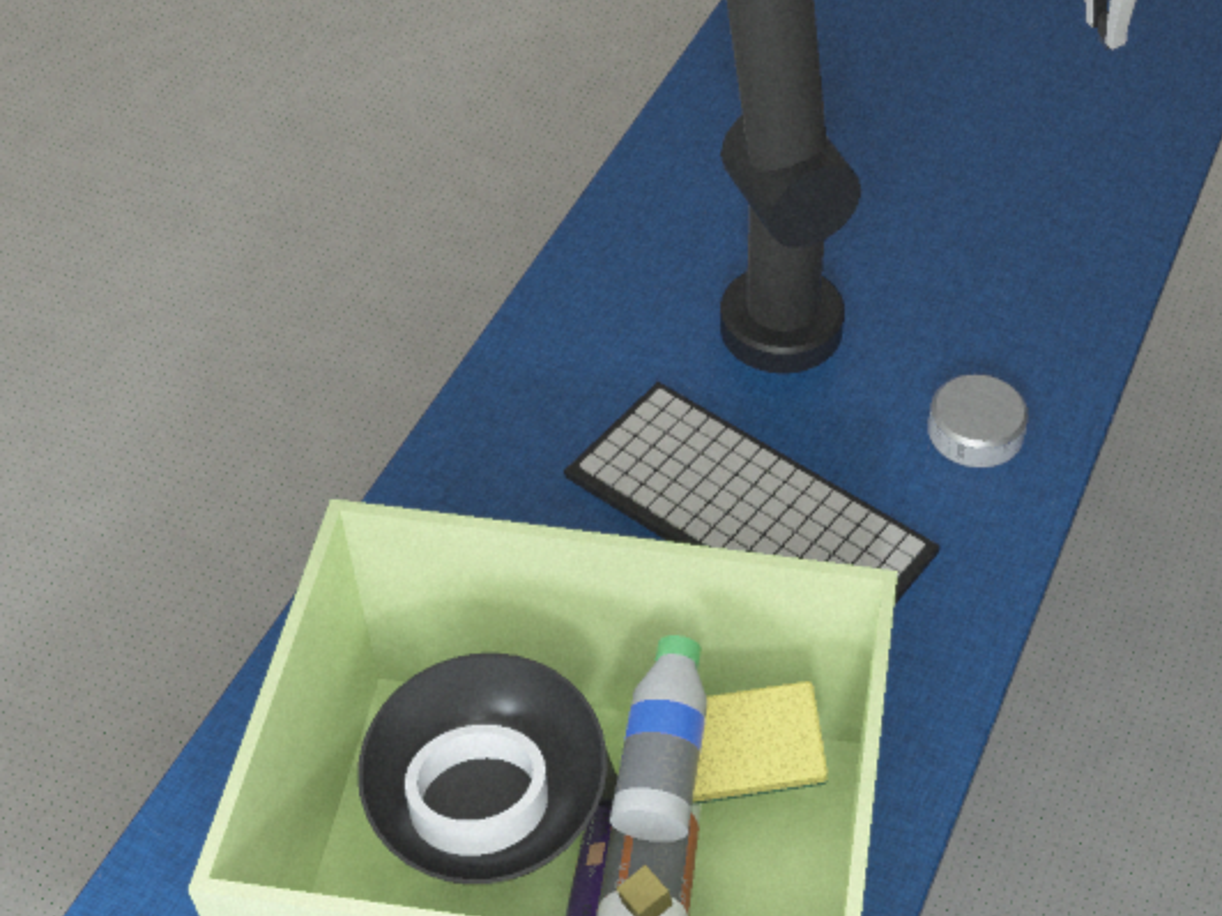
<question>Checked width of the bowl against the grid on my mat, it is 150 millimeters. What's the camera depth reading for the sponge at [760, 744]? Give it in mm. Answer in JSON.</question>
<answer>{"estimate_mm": 1175}</answer>
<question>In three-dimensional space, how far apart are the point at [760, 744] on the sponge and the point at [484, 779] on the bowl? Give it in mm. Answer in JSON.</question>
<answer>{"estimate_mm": 178}</answer>
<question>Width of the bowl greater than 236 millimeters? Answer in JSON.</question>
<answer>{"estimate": false}</answer>
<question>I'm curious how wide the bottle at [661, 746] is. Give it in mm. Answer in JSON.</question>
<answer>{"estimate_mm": 45}</answer>
